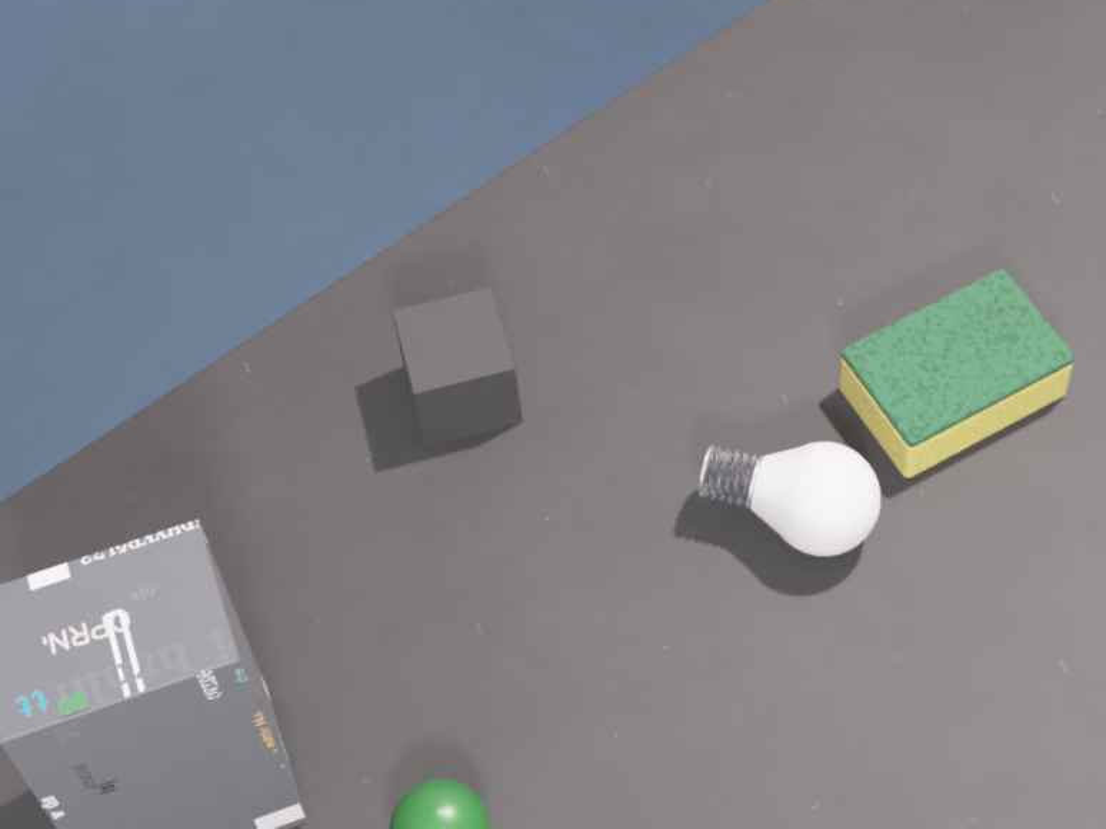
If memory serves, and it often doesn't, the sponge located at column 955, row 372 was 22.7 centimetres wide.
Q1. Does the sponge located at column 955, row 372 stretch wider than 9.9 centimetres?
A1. no

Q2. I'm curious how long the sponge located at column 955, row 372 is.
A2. 10.1 centimetres

